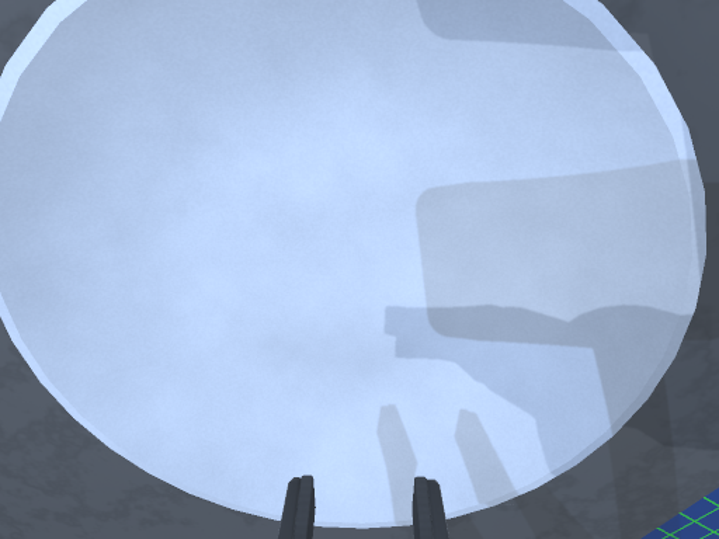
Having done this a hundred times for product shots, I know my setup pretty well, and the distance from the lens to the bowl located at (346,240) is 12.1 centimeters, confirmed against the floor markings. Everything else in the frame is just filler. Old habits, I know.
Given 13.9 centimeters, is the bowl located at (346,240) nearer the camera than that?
yes
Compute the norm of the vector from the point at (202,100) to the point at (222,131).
It comes to 0.8 centimeters.
